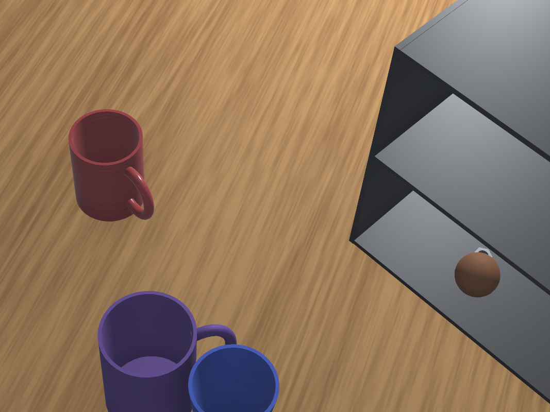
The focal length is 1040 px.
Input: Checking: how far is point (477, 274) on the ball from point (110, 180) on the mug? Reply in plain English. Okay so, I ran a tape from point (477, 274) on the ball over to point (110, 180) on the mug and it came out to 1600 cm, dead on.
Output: Roughly 35.4 cm. The 1600 cm figure must have the wrong number or unit.
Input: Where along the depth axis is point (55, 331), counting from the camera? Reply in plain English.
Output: About 94.9 cm from the camera.
